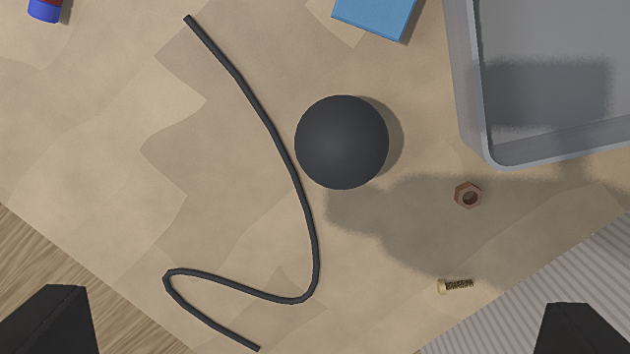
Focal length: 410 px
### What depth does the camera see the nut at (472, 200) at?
Roughly 11.2 inches

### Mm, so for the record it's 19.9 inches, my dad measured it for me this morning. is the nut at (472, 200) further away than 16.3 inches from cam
Yes

